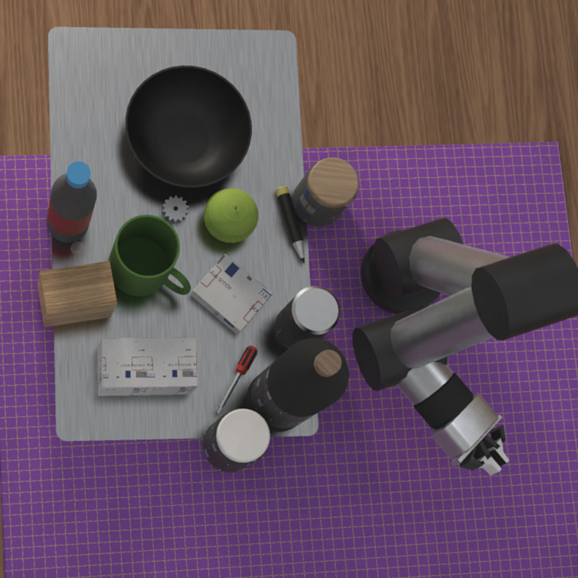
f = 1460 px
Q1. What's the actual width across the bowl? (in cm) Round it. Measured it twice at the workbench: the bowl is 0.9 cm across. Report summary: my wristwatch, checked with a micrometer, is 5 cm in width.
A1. That 0.9 cm doesn't fit this picture. I'd estimate 18 cm.

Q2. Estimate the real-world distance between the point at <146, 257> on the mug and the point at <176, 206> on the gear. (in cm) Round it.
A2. ~8 cm

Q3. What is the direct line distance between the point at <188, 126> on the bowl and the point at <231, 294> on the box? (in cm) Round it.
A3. ~26 cm

